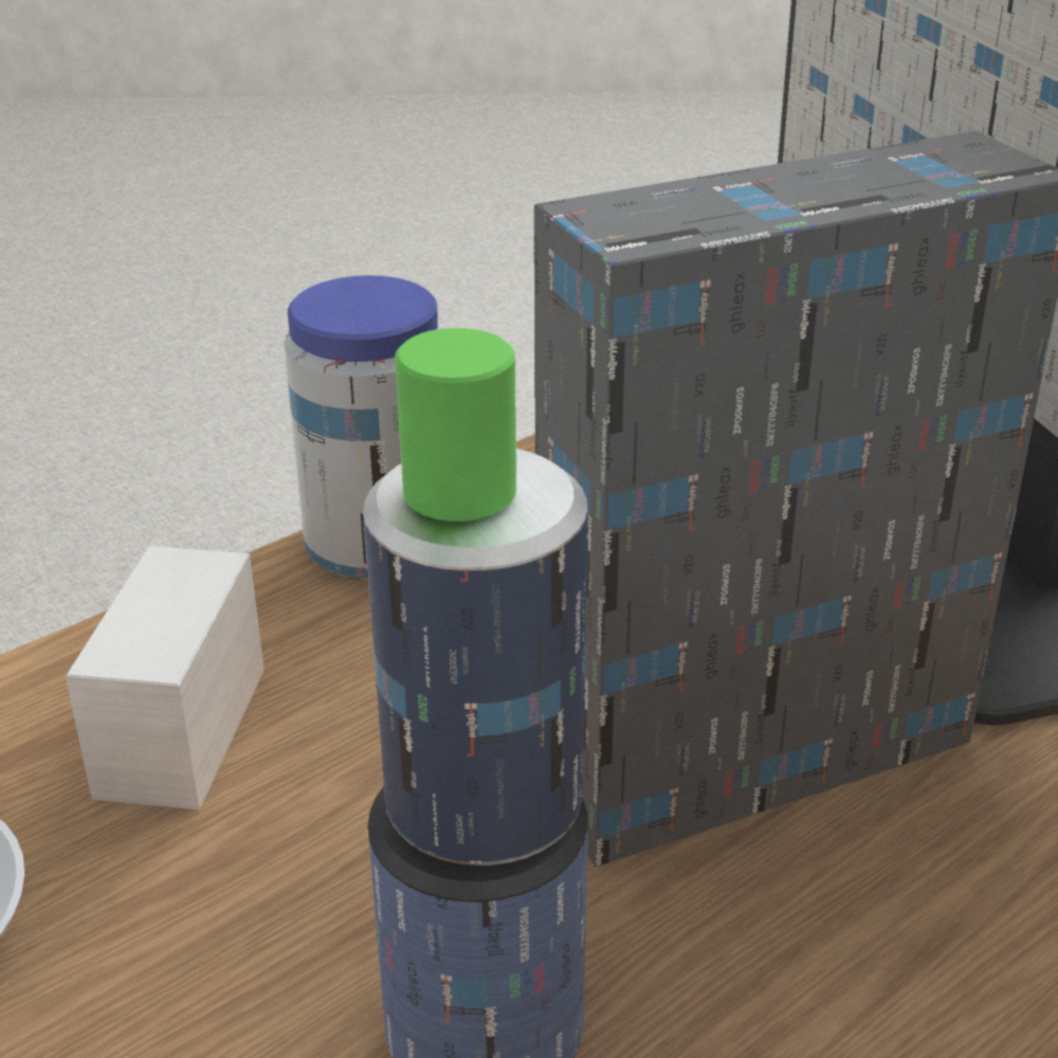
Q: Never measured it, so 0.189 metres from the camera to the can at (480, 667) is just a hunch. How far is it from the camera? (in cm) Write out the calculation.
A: Real span ≈ 6.4 cm
Endpoints: (374, 666), (584, 650)
Apparent span = sqrt((584 - 374)^2 + (666 - 650)^2) = 211 px
Focal length ≈ 1520 px
Depth = focal length * real span / apparent span = 1520 * 6.4 / 211 = 46.1 cm
